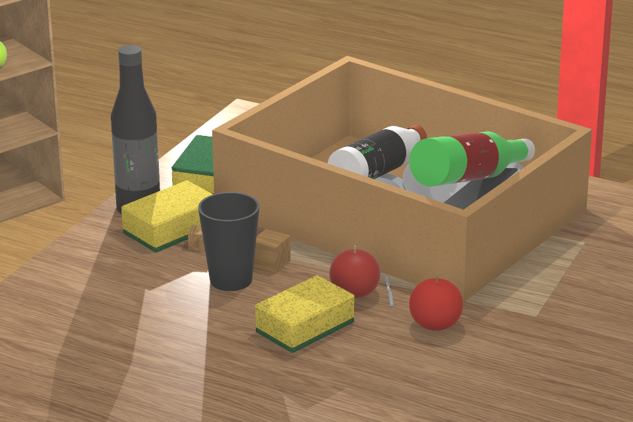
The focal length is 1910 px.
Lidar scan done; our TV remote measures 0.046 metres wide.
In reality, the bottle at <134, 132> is 0.06 metres wide.
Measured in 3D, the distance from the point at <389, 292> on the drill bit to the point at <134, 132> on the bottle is 0.41 metres.
